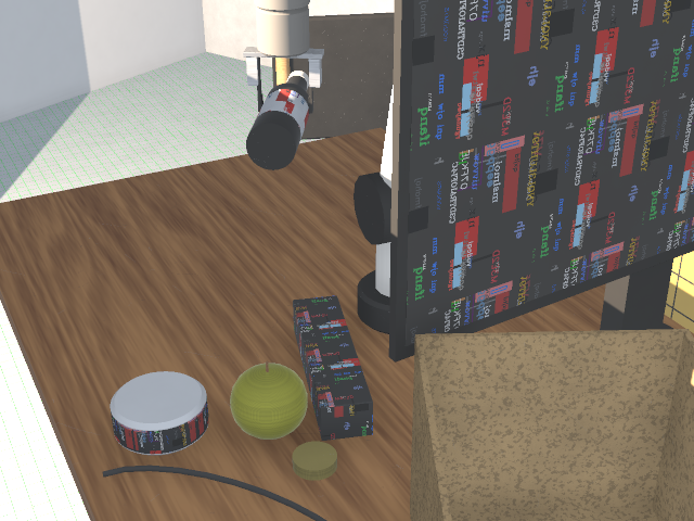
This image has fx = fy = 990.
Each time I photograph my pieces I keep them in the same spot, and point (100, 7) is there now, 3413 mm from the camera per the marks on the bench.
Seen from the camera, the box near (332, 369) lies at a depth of 763 mm.
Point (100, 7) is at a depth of 3413 mm.
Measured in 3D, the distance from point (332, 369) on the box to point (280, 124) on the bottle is 305 mm.
